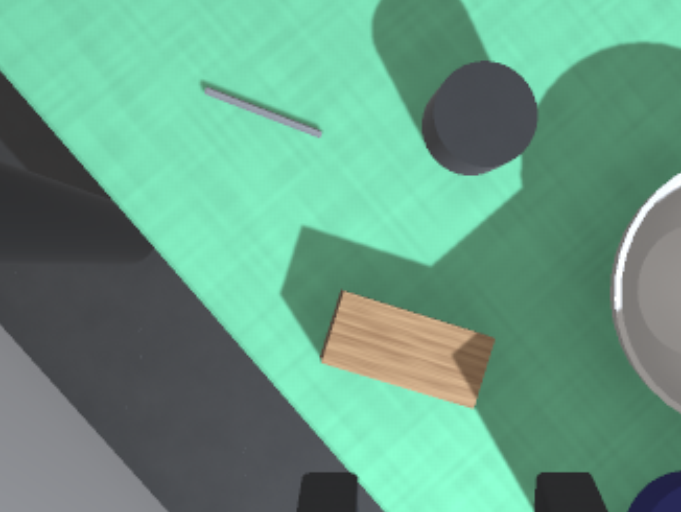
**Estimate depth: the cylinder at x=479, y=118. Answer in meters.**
0.337m

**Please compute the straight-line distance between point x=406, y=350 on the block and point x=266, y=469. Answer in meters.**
0.947m

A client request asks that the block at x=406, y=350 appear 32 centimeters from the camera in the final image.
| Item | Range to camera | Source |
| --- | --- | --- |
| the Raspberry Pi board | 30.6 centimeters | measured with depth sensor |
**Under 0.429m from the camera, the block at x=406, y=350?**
Yes

